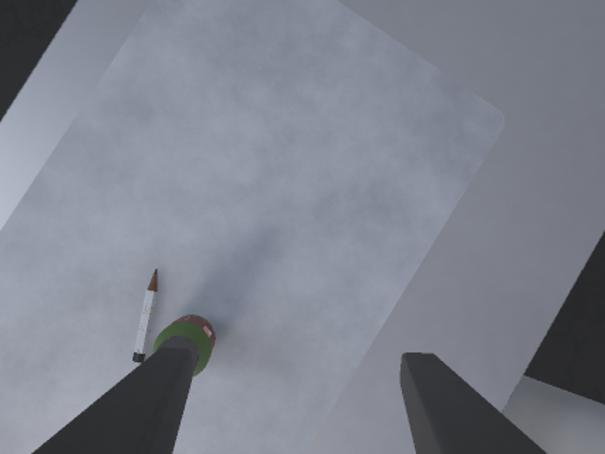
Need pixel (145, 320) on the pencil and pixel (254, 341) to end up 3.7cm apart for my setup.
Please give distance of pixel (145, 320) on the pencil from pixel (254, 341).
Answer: About 10cm.
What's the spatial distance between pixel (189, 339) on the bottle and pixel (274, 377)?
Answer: About 14.2cm.
